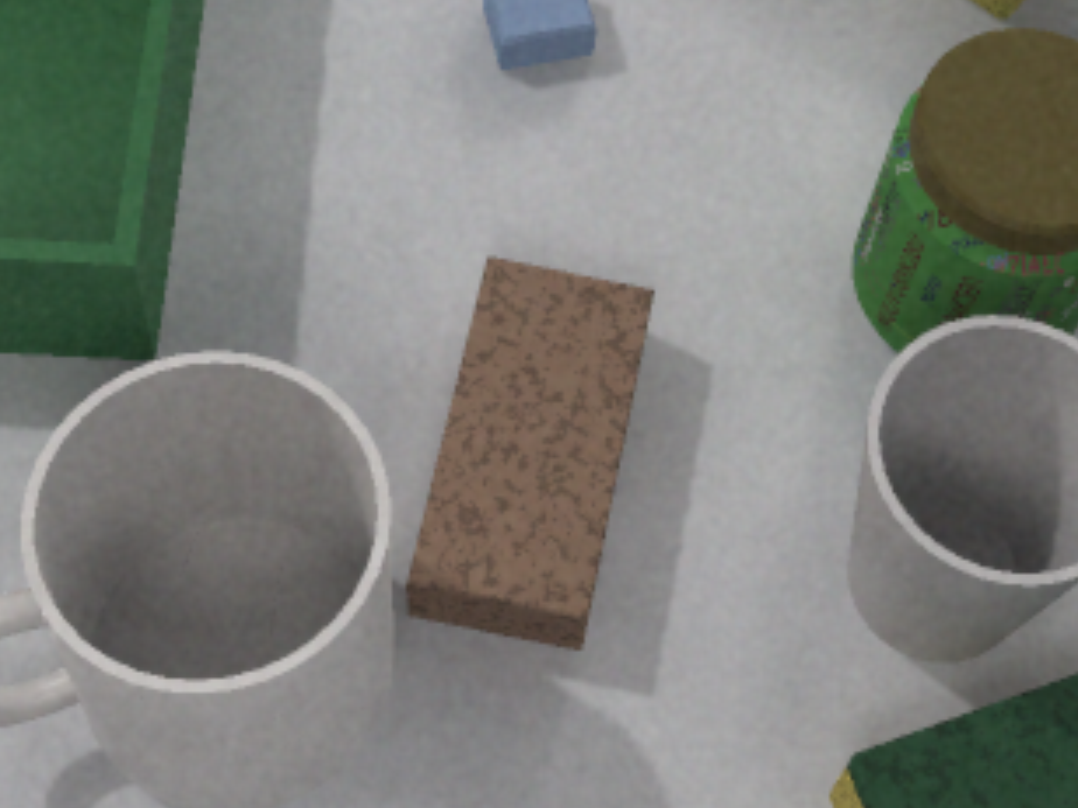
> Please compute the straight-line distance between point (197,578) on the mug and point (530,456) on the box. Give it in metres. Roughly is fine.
0.1 m
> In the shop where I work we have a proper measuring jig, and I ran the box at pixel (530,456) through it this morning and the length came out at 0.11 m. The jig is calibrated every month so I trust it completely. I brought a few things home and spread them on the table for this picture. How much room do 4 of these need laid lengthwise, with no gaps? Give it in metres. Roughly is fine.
0.44 m
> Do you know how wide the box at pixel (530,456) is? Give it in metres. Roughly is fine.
0.05 m
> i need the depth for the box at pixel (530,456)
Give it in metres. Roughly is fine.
0.65 m
